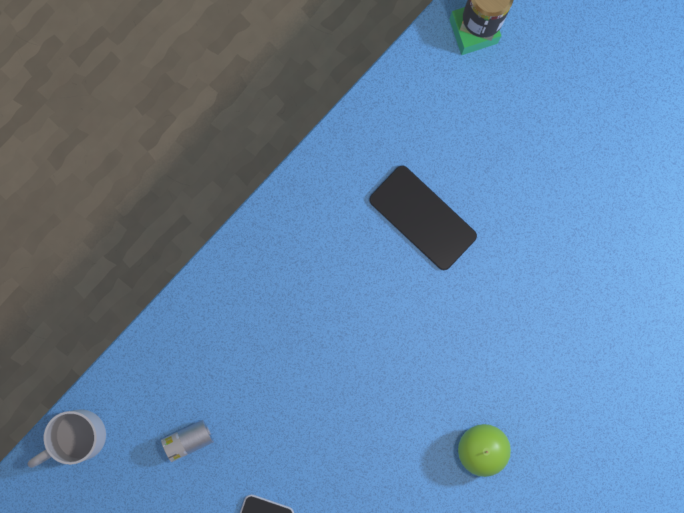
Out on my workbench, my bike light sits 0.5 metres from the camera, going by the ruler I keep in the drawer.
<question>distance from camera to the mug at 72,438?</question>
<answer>approx. 2.1 metres</answer>
